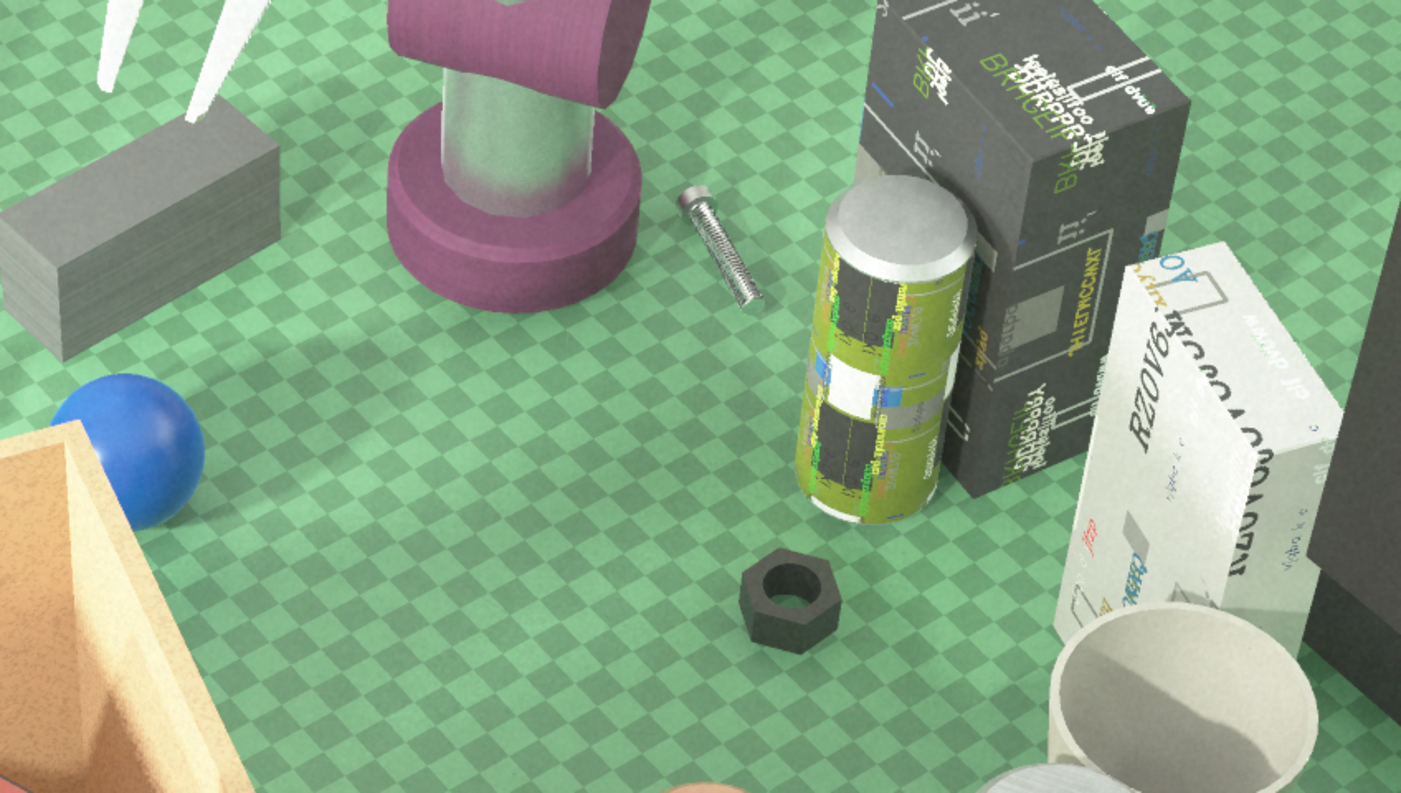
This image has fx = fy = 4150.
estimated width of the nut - 4 cm.
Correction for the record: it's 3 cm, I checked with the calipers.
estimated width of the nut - 3 cm.
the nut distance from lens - 123 cm.
